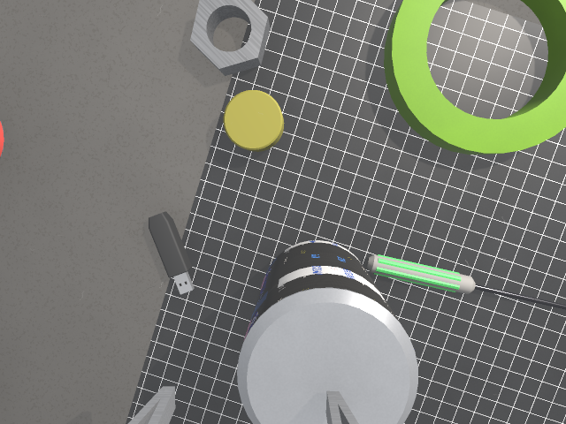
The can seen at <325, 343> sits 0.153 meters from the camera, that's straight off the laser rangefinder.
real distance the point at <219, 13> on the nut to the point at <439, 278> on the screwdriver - 0.183 meters
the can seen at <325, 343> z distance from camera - 0.153 meters
